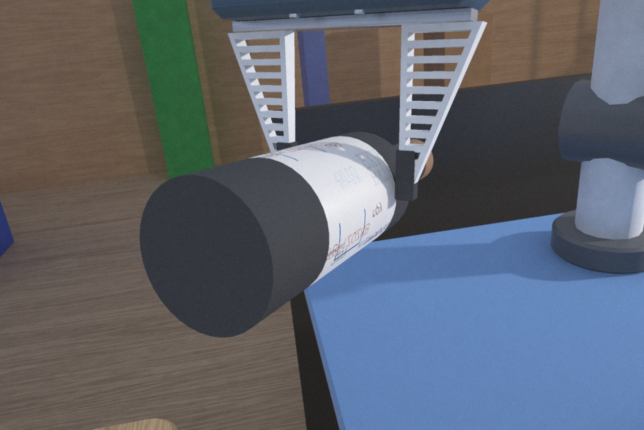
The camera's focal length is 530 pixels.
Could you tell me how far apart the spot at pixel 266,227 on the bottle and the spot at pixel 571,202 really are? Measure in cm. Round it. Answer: 101
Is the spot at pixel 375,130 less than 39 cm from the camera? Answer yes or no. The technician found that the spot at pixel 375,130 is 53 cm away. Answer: no
